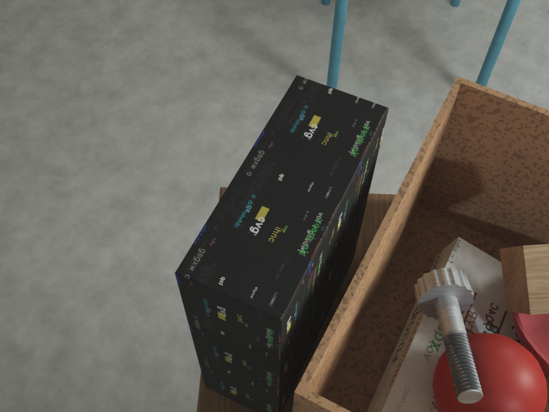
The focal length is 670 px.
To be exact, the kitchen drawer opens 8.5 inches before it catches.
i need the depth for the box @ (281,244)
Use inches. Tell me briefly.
Estimated at 14.5 inches.

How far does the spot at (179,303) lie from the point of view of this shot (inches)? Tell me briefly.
Depth: 57.4 inches.

